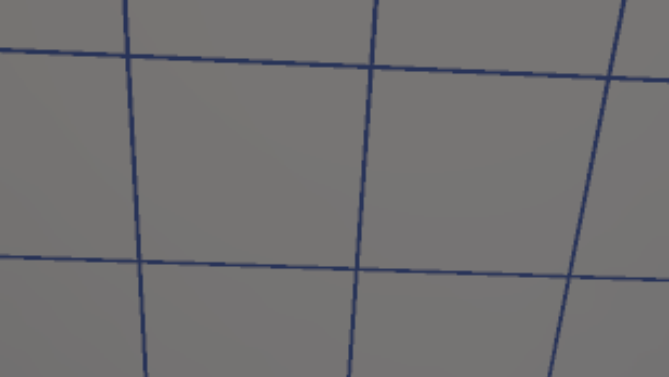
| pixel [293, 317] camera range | 3.7 inches. |
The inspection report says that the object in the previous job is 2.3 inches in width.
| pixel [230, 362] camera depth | 3.8 inches. |
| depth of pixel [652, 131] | 3.3 inches. |
